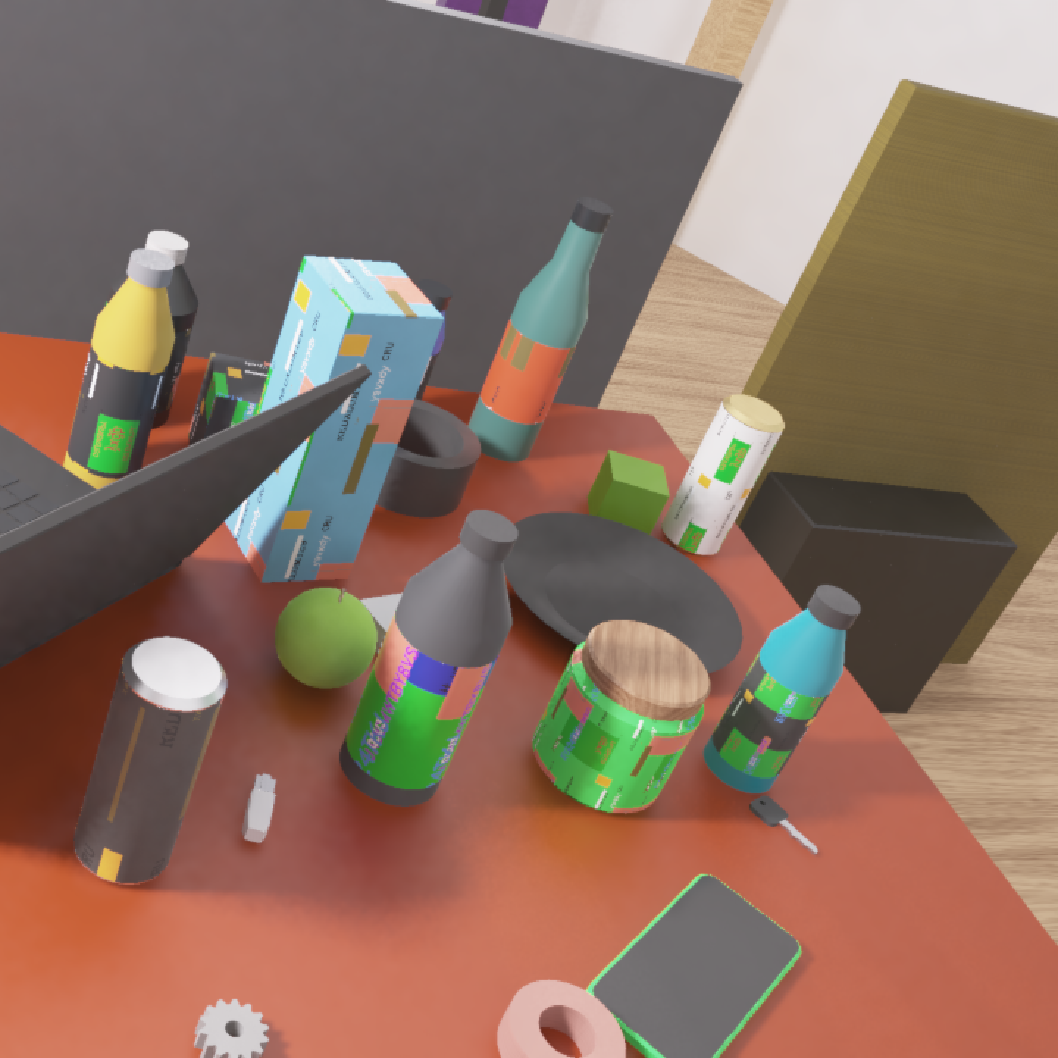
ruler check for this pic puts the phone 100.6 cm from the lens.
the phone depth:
100.6 cm
